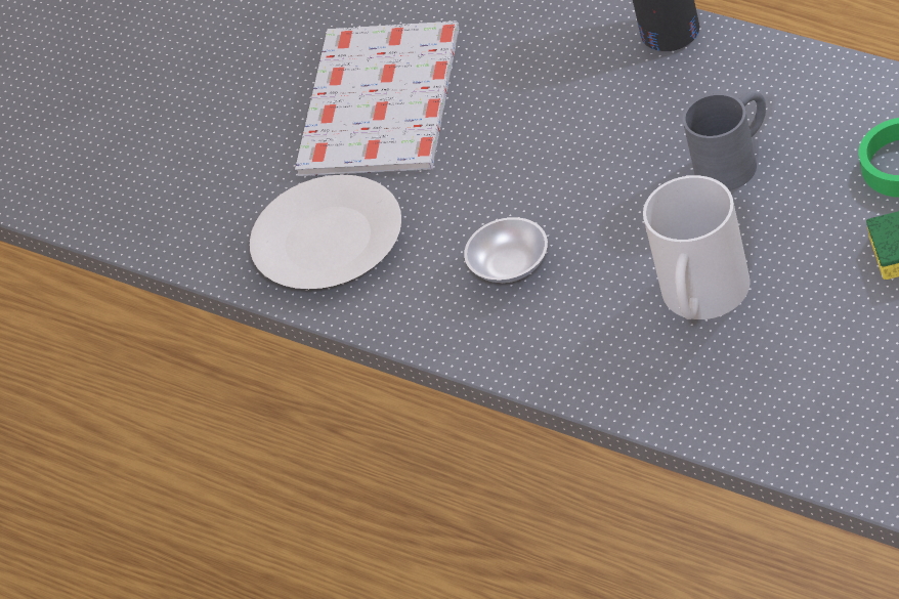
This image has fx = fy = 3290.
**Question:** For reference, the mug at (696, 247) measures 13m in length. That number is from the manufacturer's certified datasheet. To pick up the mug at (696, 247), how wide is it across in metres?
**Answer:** approximately 0.09m

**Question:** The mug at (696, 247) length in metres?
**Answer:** 13m can't be right. It looks like about 0.14m.

